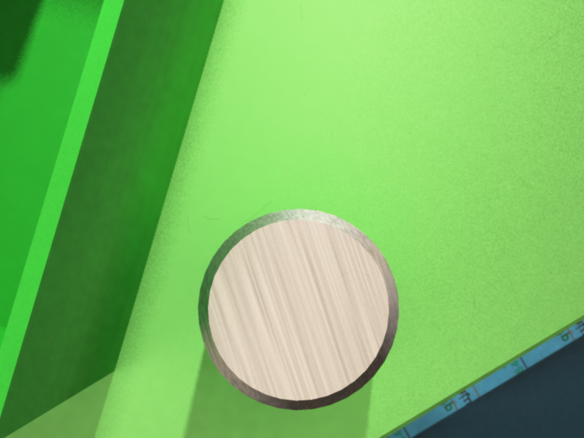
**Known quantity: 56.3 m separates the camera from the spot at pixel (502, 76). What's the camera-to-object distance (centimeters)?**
That 56.3 m doesn't fit this picture. I'd estimate 56.3 cm.

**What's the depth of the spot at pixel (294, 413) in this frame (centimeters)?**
It's 56 cm away.

